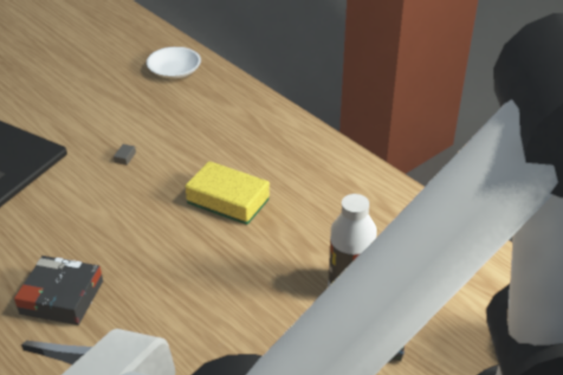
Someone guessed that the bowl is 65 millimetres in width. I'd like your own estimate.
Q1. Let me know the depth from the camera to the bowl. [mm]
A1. 1373 millimetres

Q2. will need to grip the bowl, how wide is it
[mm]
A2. 82 millimetres

